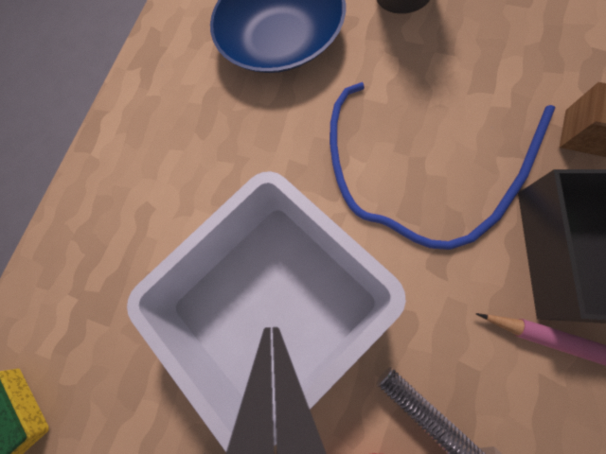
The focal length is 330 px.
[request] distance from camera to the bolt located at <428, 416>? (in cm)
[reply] 20.8
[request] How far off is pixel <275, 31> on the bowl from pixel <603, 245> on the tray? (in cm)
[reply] 31.4
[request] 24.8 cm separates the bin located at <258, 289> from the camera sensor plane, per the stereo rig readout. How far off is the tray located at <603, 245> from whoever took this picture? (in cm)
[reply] 24.8
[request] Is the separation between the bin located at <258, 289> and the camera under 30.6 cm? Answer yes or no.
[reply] yes
